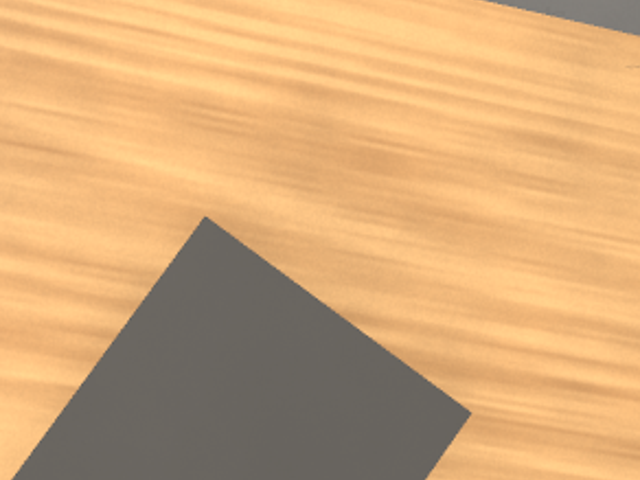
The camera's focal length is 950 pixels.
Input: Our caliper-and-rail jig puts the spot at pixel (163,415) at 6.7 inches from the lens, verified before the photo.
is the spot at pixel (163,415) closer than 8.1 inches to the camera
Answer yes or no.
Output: Yes
